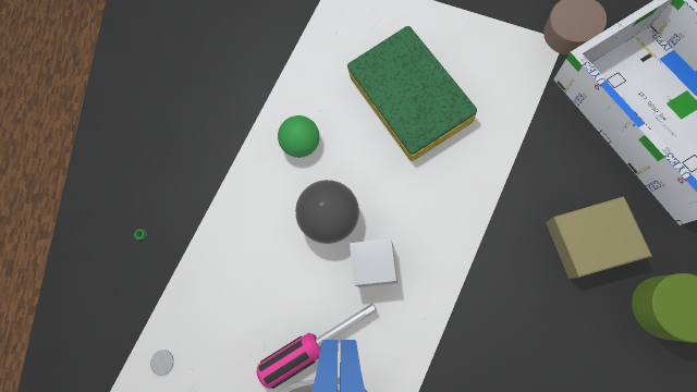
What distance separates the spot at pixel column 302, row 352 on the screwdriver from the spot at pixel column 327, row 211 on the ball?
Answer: 12 cm.
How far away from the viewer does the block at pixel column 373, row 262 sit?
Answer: 36.9 cm.
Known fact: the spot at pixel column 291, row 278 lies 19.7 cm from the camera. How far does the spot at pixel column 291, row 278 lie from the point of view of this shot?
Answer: 19.7 cm.
